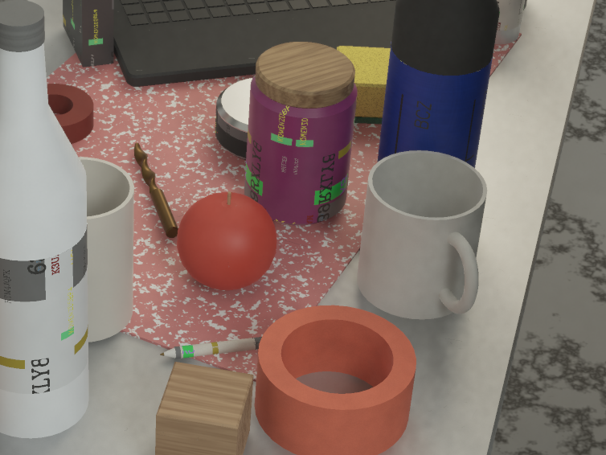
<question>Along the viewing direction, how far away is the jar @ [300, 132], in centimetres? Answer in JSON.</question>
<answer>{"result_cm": 129.2}</answer>
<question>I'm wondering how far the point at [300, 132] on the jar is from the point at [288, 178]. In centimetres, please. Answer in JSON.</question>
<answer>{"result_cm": 4.3}</answer>
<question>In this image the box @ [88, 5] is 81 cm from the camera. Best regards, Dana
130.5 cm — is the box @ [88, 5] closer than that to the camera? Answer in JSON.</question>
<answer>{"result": true}</answer>
